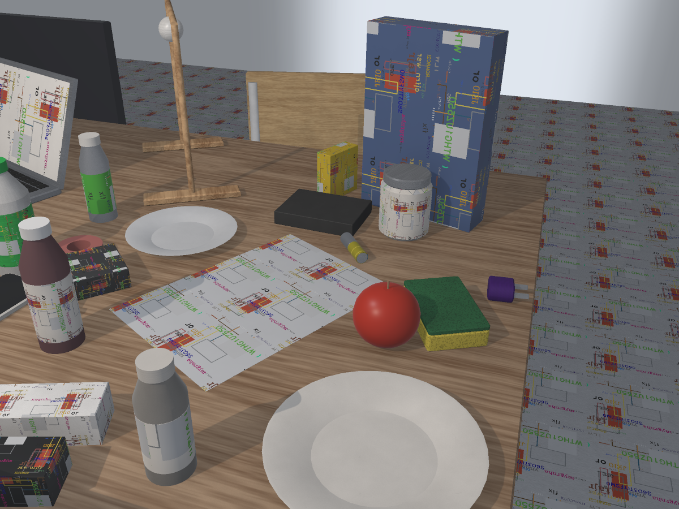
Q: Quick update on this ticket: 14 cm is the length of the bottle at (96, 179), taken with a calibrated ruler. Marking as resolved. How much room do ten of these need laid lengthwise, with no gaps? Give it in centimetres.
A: 140 cm
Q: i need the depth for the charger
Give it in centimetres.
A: 80.2 cm
